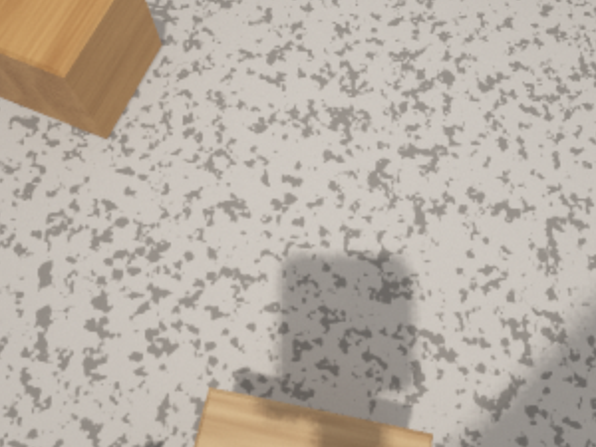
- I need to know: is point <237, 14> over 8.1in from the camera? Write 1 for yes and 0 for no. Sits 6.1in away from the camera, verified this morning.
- 0
